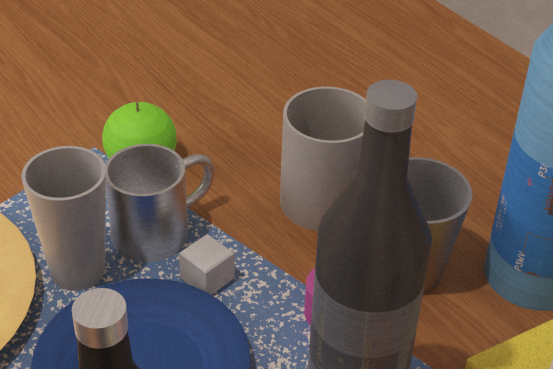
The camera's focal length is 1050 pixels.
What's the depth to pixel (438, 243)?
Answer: 0.861 m
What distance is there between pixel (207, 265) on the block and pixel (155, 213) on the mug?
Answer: 0.063 m
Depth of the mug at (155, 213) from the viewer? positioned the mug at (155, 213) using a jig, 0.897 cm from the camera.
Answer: That 0.897 cm doesn't fit this picture. I'd estimate 0.897 m.
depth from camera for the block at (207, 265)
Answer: 0.887 m
